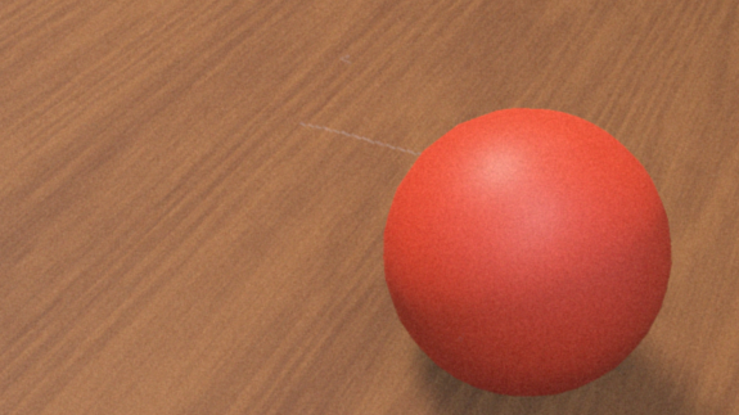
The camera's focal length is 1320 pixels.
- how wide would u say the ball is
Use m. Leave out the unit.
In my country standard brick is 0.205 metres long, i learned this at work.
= 0.041
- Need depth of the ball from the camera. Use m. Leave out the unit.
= 0.176
